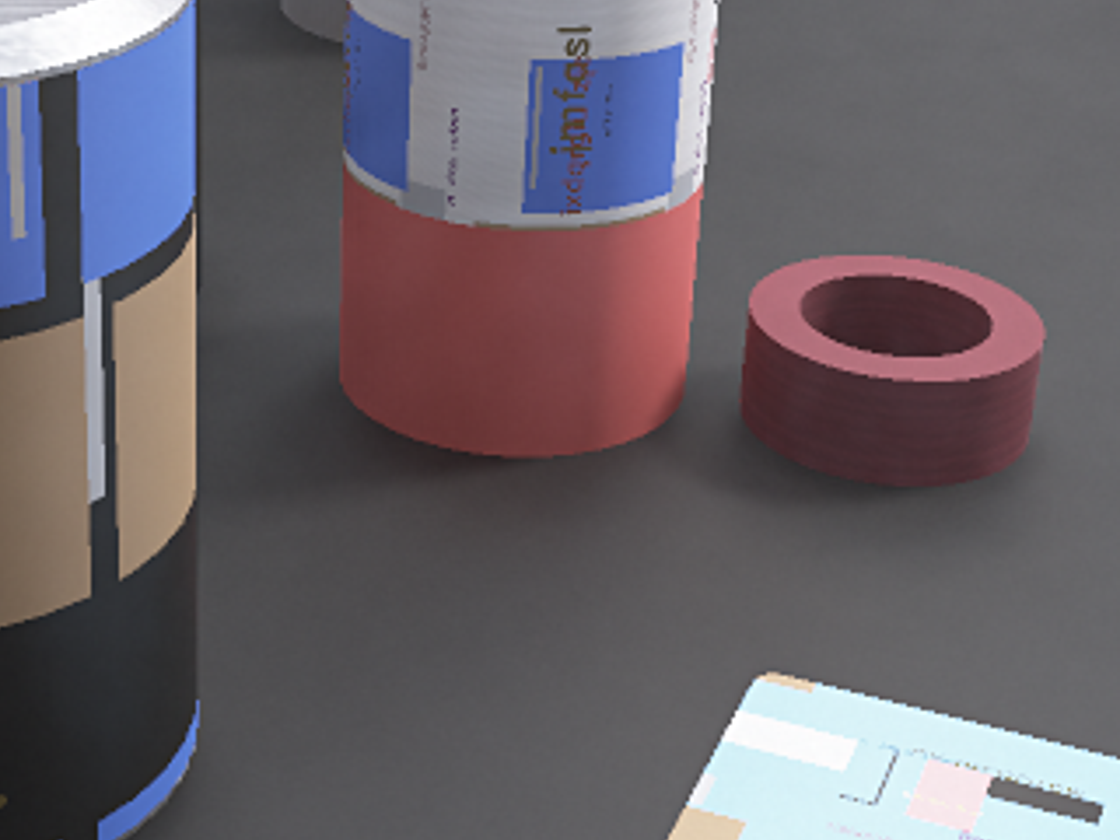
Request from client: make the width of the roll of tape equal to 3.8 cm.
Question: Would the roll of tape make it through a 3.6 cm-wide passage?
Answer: nope

